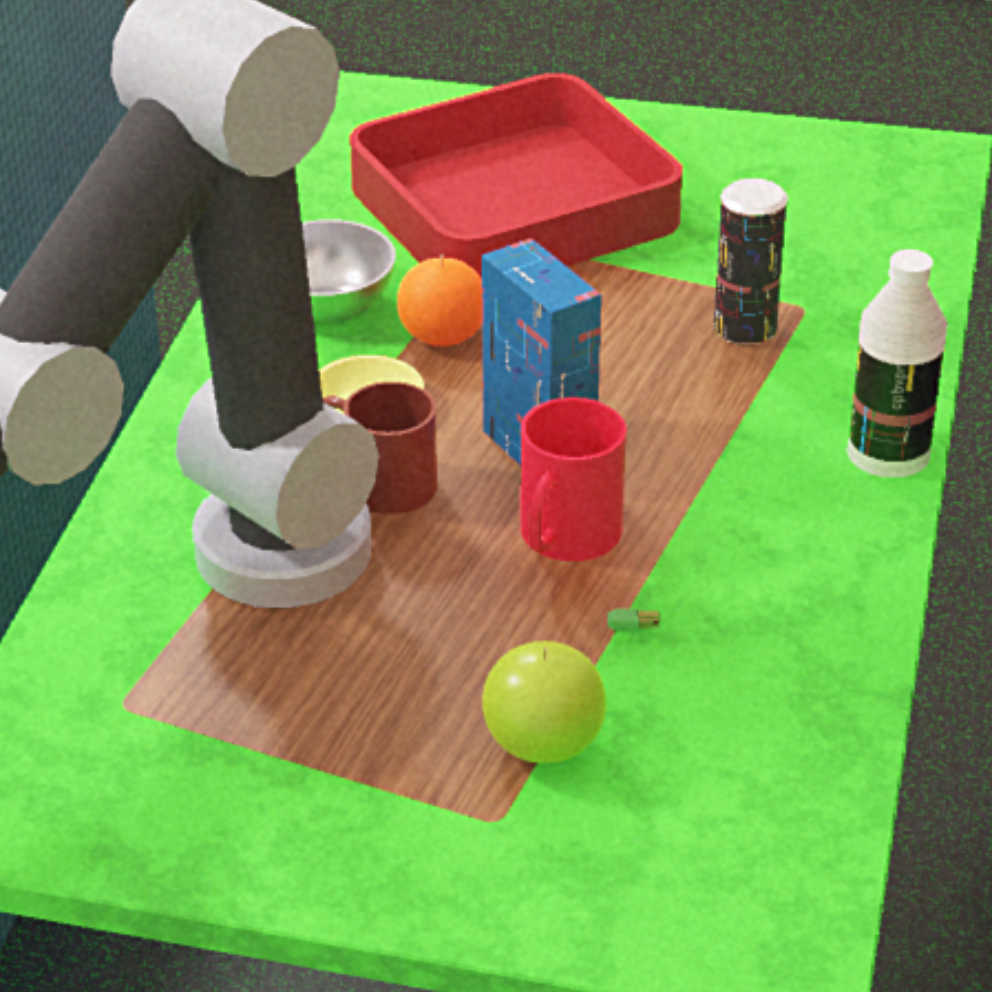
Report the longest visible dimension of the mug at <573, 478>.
My estimate is 0.12m.
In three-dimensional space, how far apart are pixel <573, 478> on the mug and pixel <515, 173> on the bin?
Roughly 0.57m.
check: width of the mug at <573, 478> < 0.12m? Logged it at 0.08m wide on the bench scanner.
yes
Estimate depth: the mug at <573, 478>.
The depth is 1.96m.
